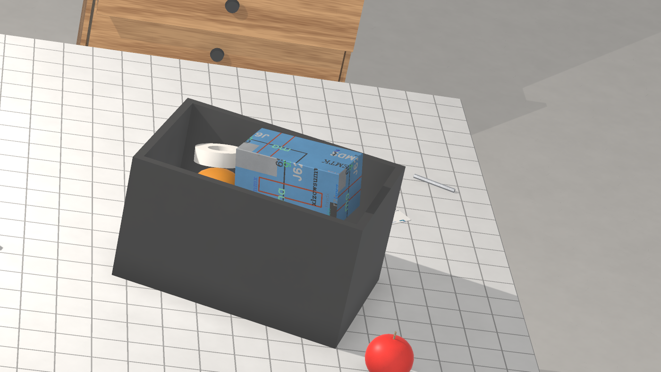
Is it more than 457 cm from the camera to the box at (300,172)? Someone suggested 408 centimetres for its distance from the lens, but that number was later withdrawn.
Nope.
